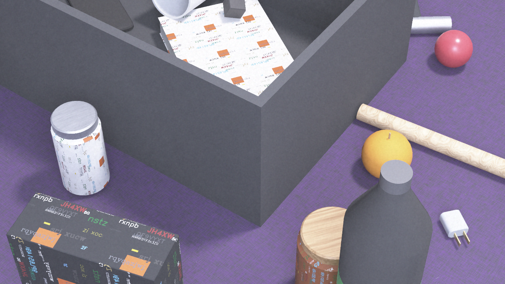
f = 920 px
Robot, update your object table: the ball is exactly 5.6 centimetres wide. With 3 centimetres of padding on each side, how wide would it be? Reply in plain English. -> Going by the figure you gave, it's 11.6 centimetres.
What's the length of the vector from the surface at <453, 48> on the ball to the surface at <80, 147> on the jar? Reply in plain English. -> I get 57.4 centimetres.
